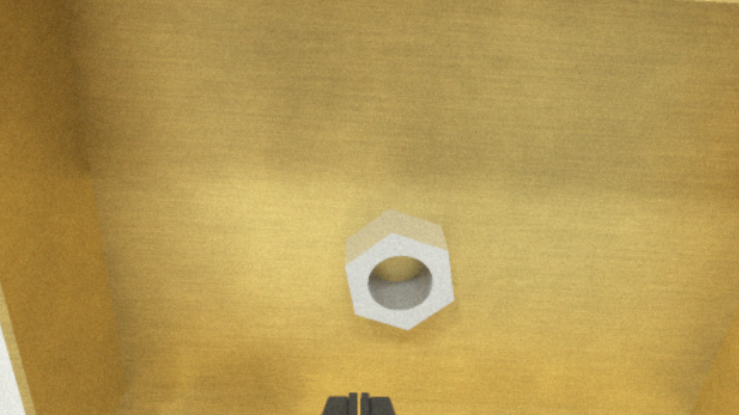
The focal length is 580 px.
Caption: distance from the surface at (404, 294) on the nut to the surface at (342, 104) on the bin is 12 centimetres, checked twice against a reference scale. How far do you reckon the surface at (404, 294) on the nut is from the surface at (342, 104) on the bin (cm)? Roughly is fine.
12 centimetres
